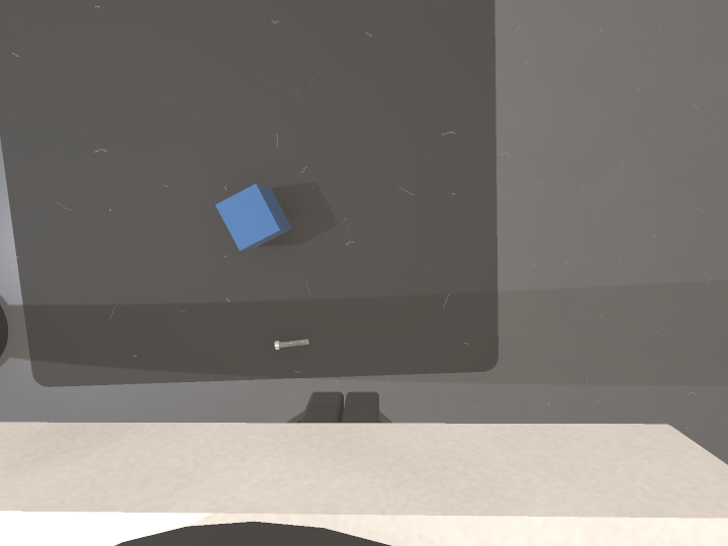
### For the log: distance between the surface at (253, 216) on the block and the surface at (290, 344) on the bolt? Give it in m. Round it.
0.12 m

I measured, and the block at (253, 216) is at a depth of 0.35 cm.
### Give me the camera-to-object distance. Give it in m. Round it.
About 0.35 m, going by the photo. Is 0.35 cm a typo?

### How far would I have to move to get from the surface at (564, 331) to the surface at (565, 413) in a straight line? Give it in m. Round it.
0.08 m

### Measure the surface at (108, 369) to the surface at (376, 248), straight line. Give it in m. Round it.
0.27 m

